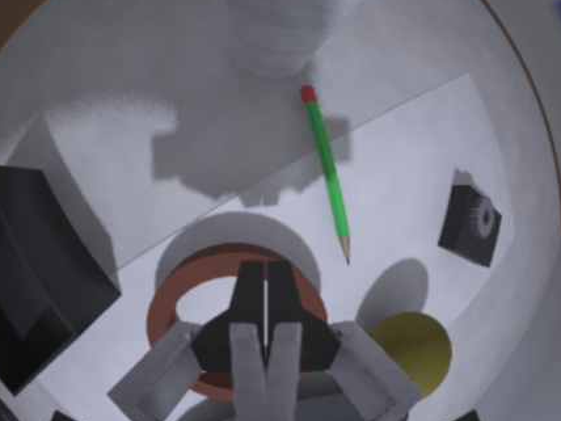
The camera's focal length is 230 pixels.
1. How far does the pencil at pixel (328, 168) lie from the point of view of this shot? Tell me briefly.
Looks like 128 millimeters.
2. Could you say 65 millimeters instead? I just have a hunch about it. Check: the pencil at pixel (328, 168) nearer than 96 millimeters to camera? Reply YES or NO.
NO
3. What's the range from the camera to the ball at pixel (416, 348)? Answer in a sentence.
I'd estimate 100 millimeters.
